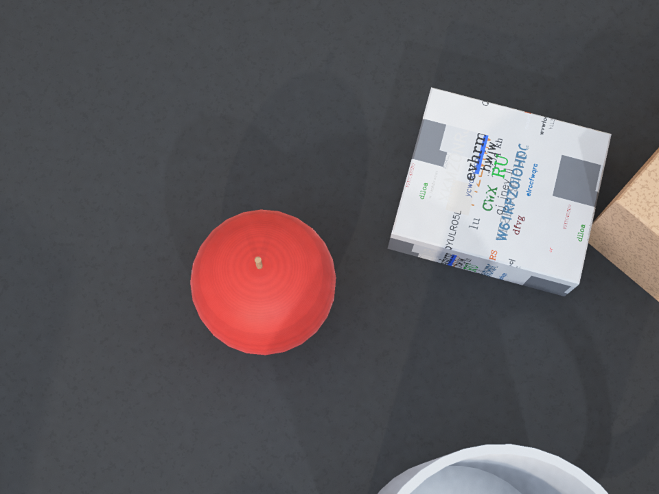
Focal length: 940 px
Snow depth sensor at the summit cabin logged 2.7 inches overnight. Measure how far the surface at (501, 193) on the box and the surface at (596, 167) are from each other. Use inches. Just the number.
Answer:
1.7
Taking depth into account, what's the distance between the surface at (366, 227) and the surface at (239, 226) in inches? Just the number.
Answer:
3
